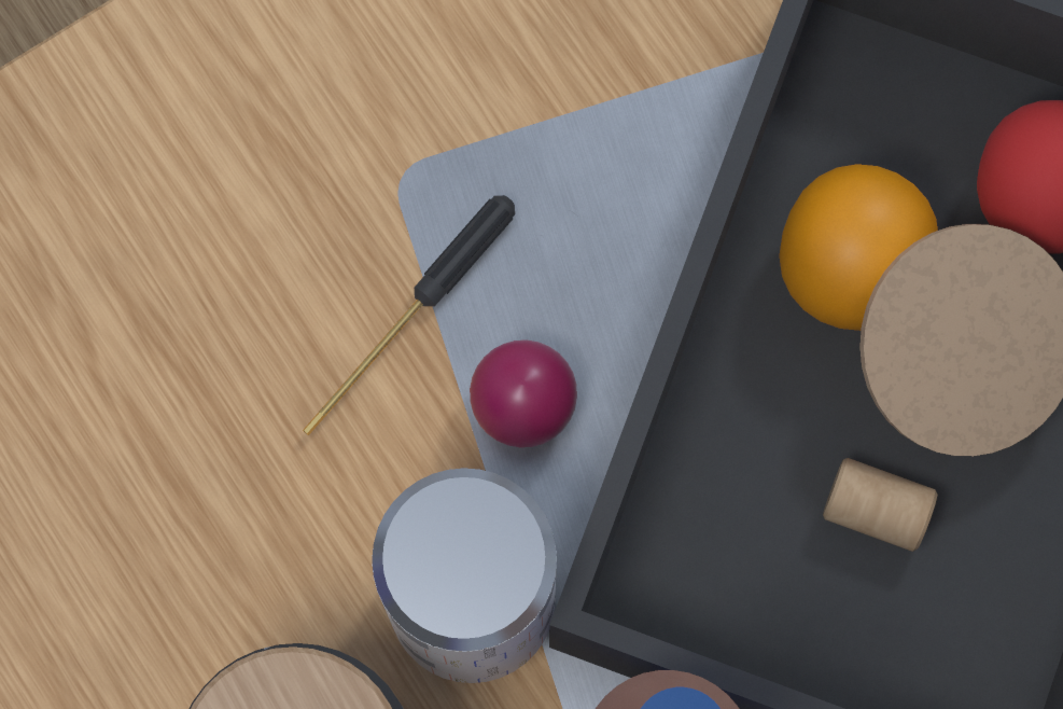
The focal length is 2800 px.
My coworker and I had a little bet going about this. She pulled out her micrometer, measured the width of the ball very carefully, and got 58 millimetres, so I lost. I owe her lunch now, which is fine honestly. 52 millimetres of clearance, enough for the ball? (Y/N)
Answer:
N
